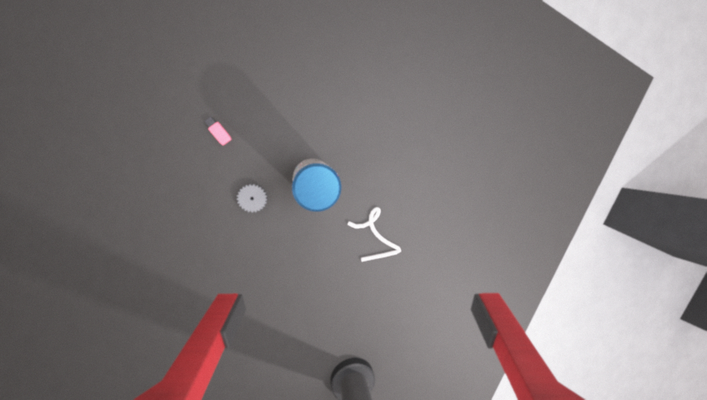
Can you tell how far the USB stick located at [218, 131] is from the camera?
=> 44.4 centimetres
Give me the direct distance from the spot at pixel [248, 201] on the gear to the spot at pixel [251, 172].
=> 4.7 centimetres
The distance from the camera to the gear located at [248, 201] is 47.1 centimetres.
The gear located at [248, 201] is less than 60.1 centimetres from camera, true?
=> yes
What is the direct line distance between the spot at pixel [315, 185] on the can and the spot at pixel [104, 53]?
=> 35.9 centimetres
